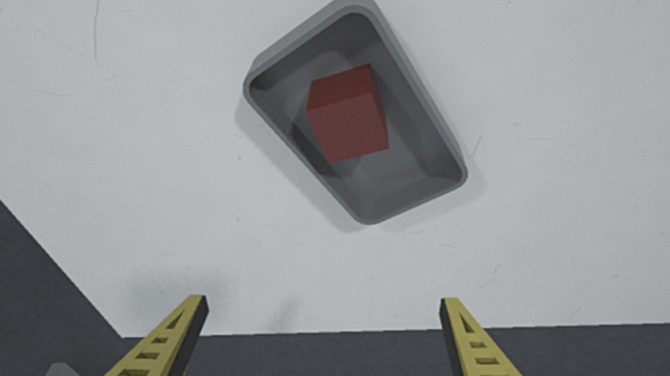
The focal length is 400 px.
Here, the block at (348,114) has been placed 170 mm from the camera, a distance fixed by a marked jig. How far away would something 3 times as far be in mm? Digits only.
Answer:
510
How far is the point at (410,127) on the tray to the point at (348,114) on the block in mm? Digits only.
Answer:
49
